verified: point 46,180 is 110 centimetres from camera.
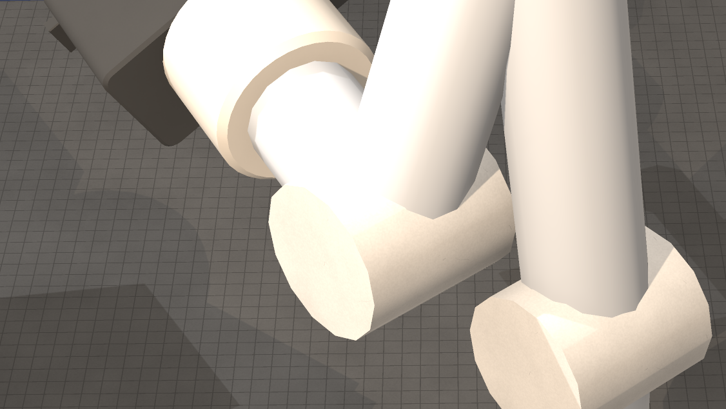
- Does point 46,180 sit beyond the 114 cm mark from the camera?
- no
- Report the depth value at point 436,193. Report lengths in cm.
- approx. 71.5 cm
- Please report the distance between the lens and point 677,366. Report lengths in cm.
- approx. 76.1 cm
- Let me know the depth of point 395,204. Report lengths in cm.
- approx. 71.5 cm
